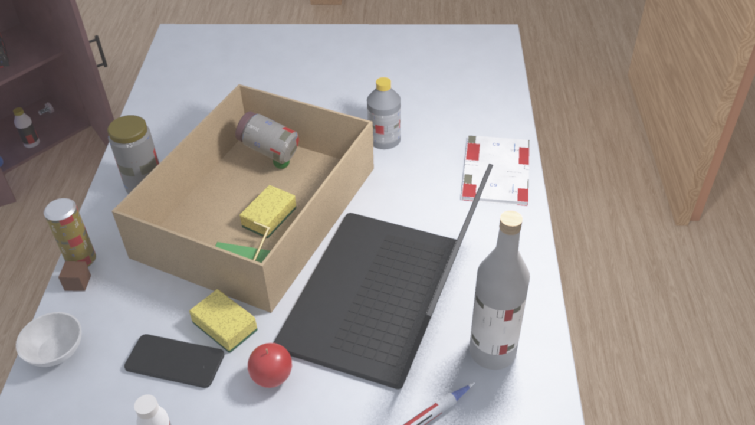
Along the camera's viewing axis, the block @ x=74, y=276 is 1.35 m out.
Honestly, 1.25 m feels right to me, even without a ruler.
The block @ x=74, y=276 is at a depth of 1.35 m.
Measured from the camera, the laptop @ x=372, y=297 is 1.33 m away.
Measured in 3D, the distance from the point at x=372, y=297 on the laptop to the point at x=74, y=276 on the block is 0.51 m.
